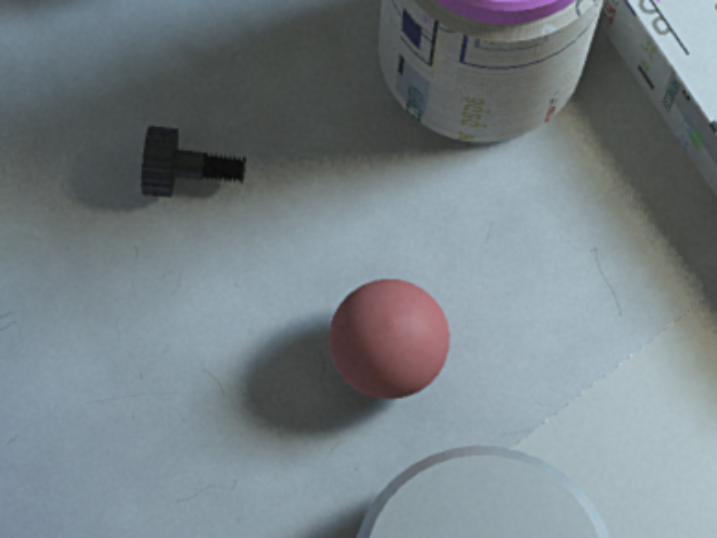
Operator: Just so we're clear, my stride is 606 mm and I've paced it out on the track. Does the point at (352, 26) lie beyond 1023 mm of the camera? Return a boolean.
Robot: False
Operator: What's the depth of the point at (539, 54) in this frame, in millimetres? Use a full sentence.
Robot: Relative to the camera, the point at (539, 54) sits at a depth of 768 mm.
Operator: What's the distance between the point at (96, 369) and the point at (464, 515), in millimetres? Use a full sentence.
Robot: As the crow flies, the point at (96, 369) to the point at (464, 515) is 139 mm.
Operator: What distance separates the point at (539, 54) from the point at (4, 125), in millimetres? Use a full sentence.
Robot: The distance from the point at (539, 54) to the point at (4, 125) is 199 mm.
